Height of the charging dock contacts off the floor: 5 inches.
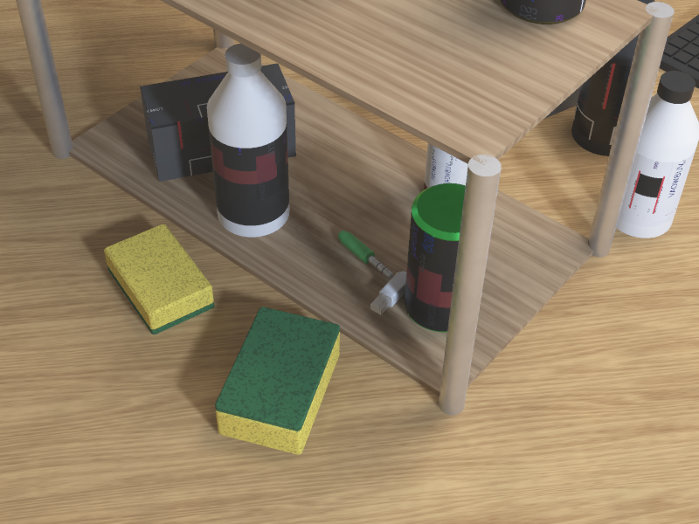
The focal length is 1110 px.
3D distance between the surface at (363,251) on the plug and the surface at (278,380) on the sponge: 7 inches
